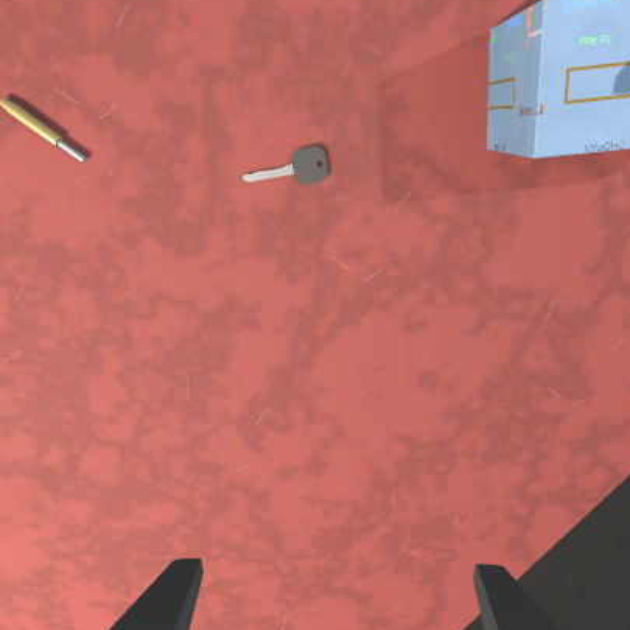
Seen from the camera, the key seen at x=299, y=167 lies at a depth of 338 millimeters.
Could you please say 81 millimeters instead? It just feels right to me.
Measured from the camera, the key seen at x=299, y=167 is 338 millimeters away.
